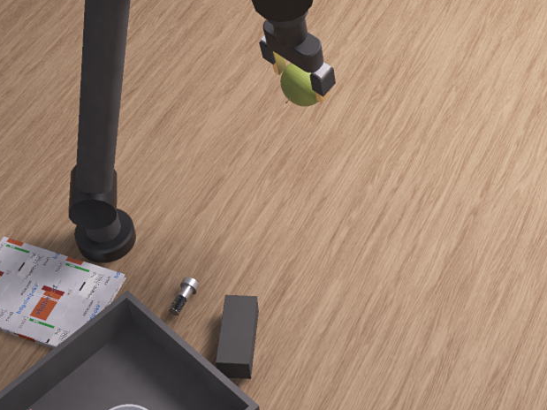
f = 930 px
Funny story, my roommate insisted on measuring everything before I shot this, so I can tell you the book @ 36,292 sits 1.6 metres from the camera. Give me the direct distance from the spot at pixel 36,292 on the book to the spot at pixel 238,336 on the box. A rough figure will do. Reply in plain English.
A string stretched from the spot at pixel 36,292 on the book to the spot at pixel 238,336 on the box would measure 0.4 metres.

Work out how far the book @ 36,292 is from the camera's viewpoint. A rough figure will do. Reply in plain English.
The book @ 36,292 is at a depth of 1.6 metres.

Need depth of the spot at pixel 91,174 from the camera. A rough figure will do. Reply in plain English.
Measured from the camera, the spot at pixel 91,174 is 1.5 metres away.

